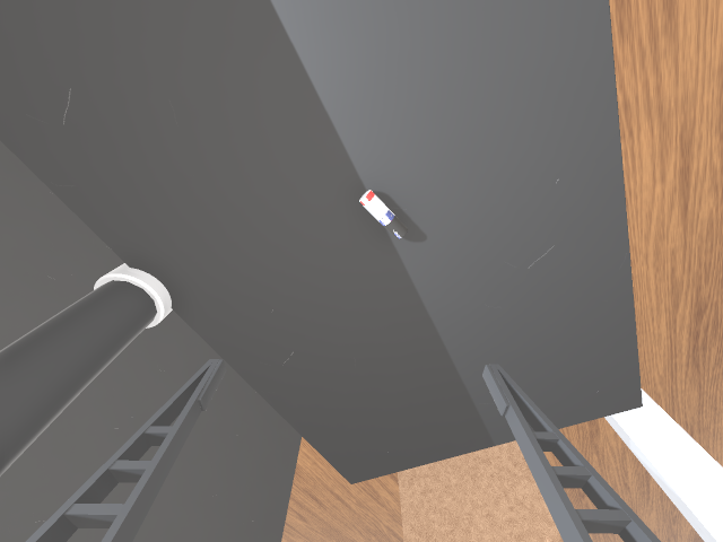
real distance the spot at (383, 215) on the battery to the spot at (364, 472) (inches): 22.7
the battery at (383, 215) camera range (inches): 12.7
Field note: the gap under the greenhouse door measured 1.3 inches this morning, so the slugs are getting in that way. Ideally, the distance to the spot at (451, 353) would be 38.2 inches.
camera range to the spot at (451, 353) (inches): 17.6
